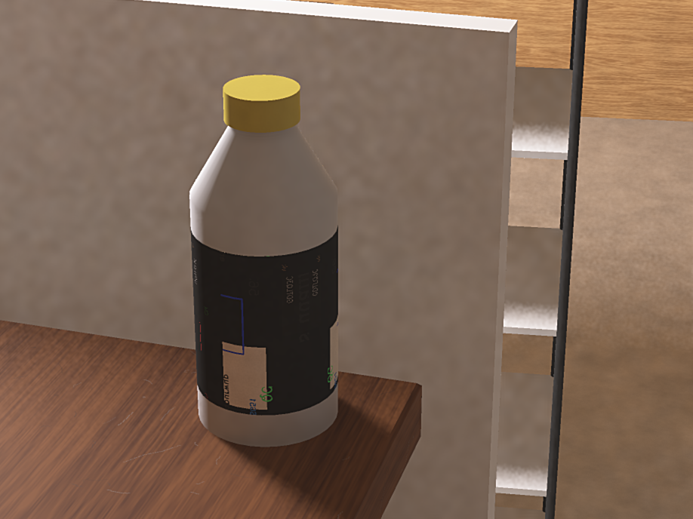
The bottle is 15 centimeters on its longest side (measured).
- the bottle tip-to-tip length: 15 centimeters.
